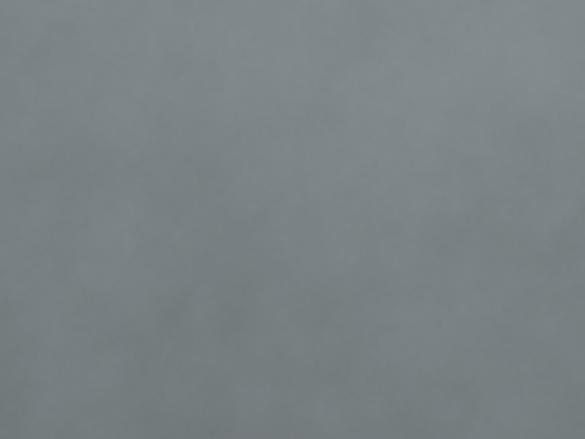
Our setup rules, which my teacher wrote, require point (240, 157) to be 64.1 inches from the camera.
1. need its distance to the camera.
The camera is 10.3 inches from point (240, 157).
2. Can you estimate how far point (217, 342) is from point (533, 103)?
Roughly 6.5 inches in a straight line.
